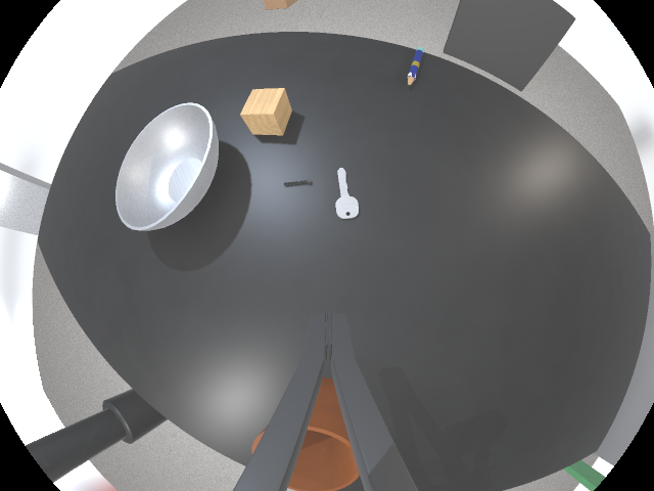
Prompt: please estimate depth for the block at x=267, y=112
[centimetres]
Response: Somewhere near 19.1cm.

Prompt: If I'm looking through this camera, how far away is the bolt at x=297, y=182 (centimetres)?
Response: 21.5cm or so.

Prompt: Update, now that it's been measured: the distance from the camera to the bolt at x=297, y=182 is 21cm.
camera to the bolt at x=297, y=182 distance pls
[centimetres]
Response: Using the given value, 21cm.

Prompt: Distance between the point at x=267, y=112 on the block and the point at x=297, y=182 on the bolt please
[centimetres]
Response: It comes to 7.8cm.

